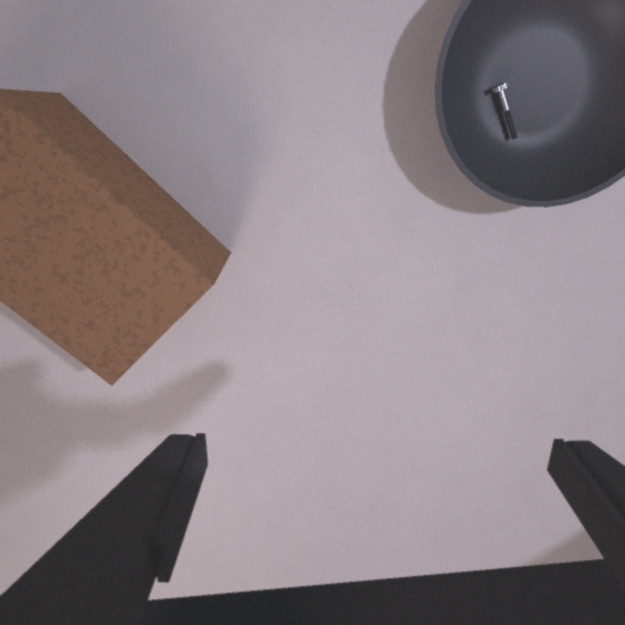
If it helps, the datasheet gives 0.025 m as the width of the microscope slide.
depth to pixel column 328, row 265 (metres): 0.271
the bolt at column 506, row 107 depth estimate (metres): 0.232
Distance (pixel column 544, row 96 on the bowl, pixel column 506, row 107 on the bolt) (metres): 0.021
